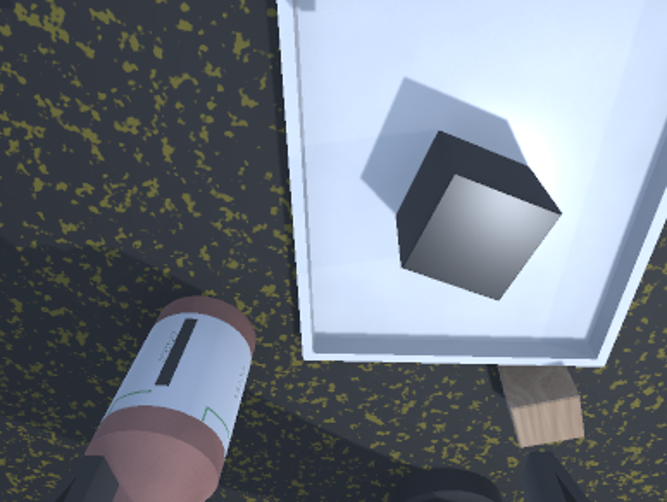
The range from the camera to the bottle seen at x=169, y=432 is 20 cm.
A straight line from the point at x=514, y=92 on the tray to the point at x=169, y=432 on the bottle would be 20 cm long.
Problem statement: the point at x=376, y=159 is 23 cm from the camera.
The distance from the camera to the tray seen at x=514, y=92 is 21 cm.
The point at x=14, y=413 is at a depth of 36 cm.
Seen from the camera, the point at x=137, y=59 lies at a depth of 22 cm.
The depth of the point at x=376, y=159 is 23 cm.
